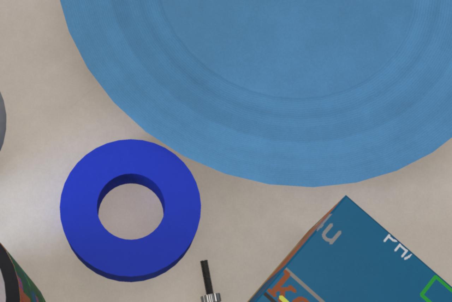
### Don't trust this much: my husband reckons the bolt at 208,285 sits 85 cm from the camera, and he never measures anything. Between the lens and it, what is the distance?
Estimated at 39.5 cm.

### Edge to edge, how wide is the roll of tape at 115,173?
About 6.6 cm across.

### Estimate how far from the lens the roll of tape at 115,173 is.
Roughly 39.3 cm from the viewpoint.

